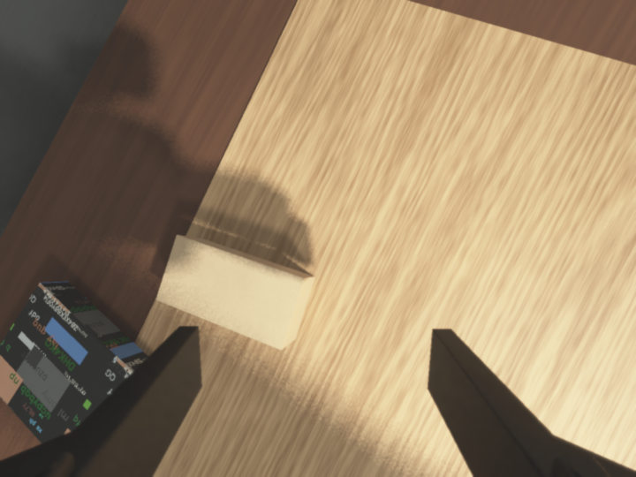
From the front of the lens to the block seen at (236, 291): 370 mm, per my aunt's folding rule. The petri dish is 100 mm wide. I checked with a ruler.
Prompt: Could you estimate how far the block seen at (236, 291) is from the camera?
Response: 370 mm

